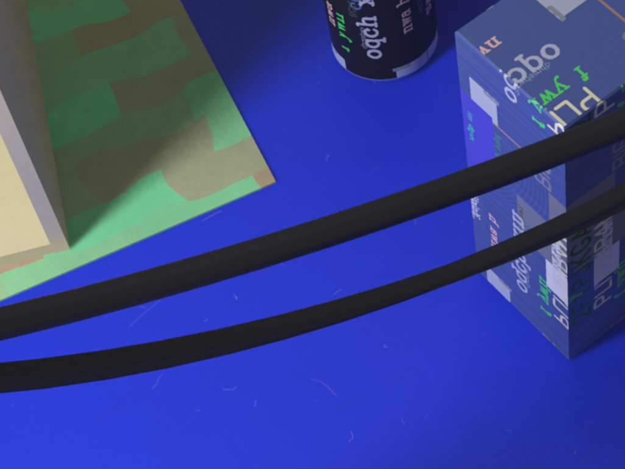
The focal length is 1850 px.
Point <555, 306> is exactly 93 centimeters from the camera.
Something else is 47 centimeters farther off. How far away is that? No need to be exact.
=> 140 centimeters
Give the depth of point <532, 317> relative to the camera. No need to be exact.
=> 97 centimeters
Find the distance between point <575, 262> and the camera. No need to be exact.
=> 89 centimeters
